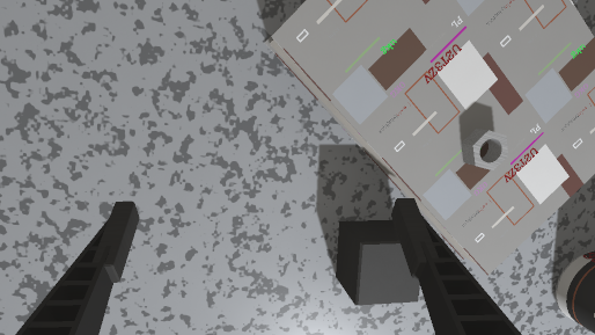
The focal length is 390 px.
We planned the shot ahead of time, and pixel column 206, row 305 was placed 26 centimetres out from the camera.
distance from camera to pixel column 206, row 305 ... 26 centimetres
